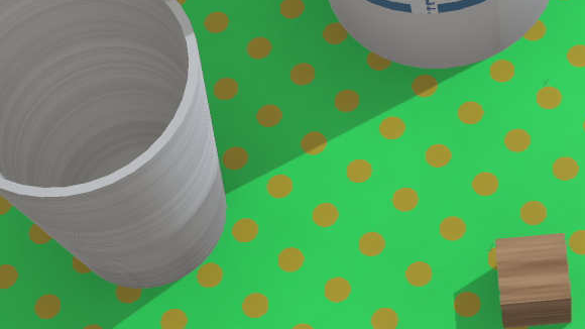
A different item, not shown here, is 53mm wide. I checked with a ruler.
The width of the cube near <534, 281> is 23mm.
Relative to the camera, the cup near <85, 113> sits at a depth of 578mm.
